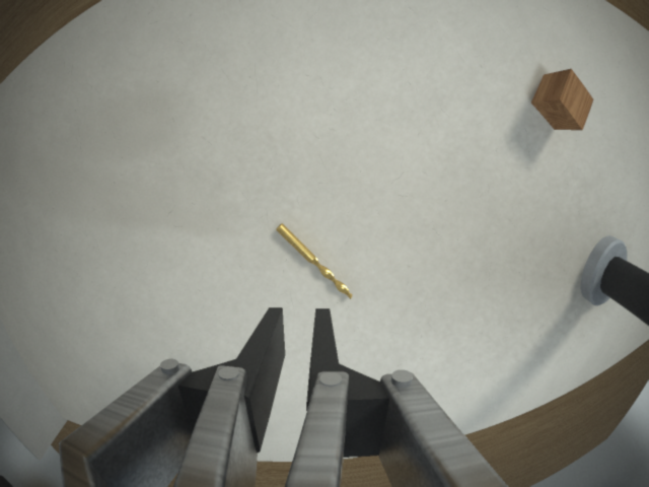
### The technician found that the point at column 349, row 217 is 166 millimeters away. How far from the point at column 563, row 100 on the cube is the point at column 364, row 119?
Approximately 130 millimeters.

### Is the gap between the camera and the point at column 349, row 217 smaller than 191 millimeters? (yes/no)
Yes.

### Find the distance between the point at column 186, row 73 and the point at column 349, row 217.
Approximately 136 millimeters.

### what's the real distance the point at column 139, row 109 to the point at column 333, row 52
Approximately 126 millimeters.

